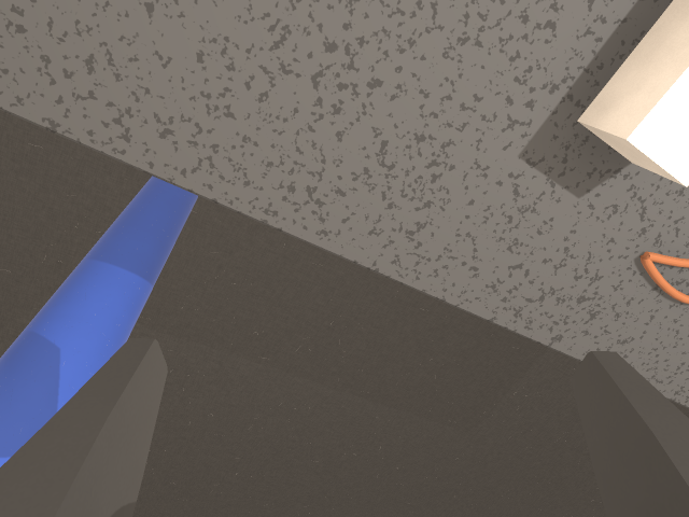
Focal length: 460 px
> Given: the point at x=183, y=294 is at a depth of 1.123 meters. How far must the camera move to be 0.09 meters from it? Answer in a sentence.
It works out to 1.033 meters.
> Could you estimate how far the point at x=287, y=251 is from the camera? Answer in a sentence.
The camera is 1.097 meters from the point at x=287, y=251.
